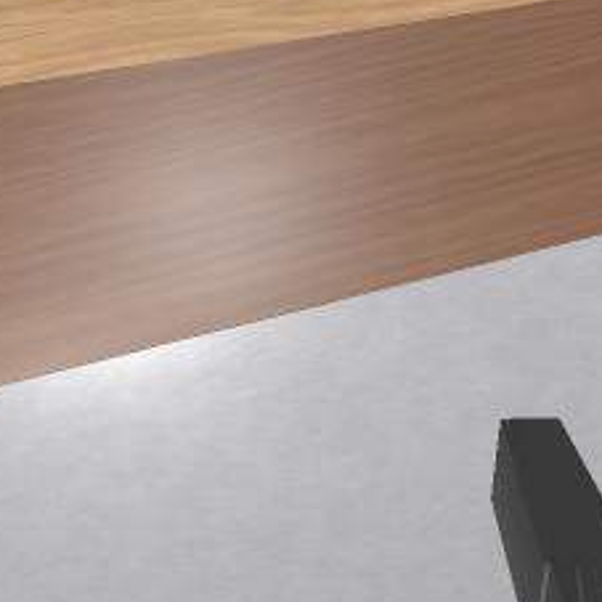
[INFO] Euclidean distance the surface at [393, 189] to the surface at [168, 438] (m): 1.246
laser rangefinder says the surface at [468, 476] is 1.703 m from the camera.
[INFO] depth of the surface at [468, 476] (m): 1.703
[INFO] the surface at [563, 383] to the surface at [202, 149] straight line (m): 1.327
